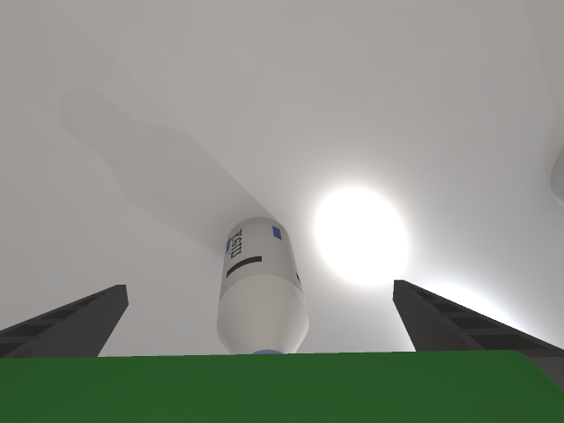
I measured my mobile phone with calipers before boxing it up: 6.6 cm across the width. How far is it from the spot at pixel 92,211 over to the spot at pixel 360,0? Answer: Around 27.9 cm.
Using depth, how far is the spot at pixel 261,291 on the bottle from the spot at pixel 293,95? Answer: Around 15.8 cm.
